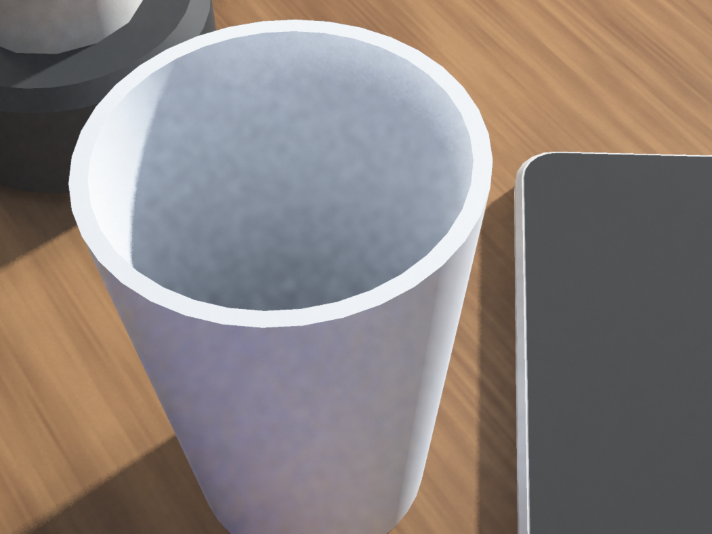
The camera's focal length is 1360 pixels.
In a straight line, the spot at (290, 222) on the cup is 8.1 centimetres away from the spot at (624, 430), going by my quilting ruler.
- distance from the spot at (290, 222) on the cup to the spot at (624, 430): 8.1 centimetres
